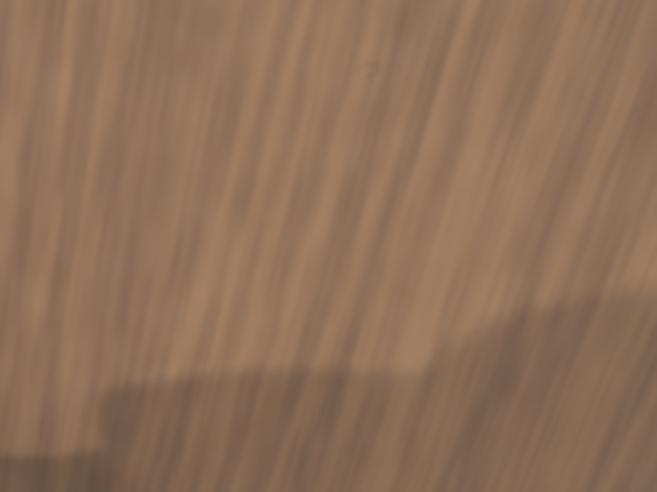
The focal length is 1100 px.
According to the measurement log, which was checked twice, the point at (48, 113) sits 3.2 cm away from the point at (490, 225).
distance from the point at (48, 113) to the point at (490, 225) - 3.2 cm
